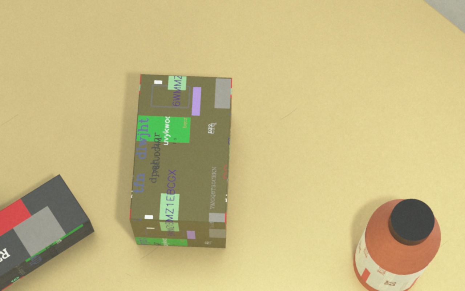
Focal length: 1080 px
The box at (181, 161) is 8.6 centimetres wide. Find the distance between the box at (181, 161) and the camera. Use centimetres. 98.3 cm
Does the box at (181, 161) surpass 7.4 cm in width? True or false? true
